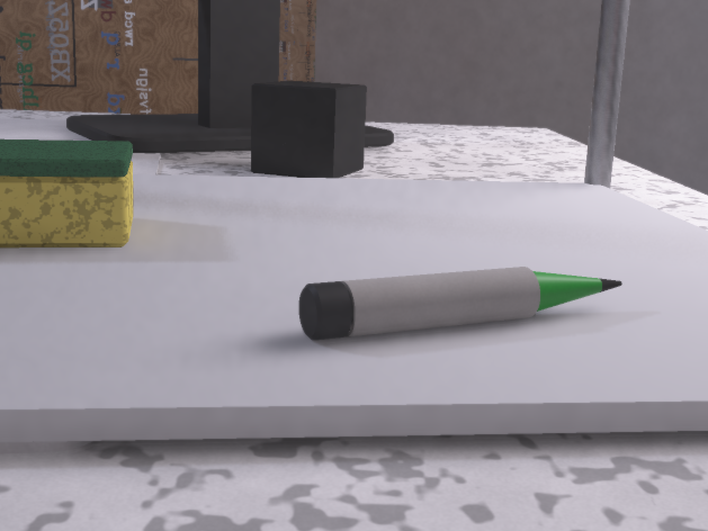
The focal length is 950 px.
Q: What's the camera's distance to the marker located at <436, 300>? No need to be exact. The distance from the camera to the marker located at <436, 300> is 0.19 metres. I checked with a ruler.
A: 0.19 metres.
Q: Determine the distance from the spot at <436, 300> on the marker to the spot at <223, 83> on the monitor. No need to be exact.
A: About 0.38 metres.
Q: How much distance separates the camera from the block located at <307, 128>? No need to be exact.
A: About 0.43 metres.
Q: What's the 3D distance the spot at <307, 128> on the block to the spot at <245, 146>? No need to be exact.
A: About 0.09 metres.
